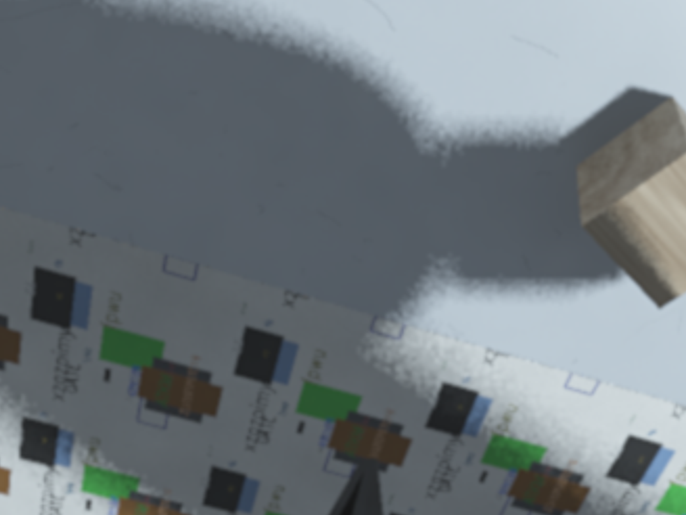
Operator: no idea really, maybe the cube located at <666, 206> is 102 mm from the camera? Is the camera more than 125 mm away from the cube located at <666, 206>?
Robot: yes
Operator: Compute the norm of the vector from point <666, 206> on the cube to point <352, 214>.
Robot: About 72 mm, straight-line.
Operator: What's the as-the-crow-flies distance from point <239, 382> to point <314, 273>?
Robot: That's roughly 40 mm.
